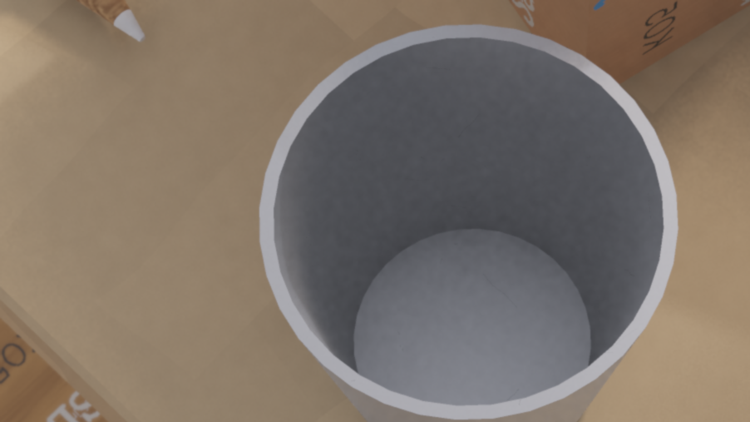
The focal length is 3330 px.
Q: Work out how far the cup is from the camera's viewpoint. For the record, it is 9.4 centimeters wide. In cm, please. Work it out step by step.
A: Actual span = 9.4 cm (from the question)
Endpoints: (295, 111), (627, 352)
Span in pixels = sqrt((627 - 295)^2 + (352 - 111)^2) = 410 px
Depth = focal length * actual span / span in pixels = 3330 * 9.4 / 410 = 76.3 cm
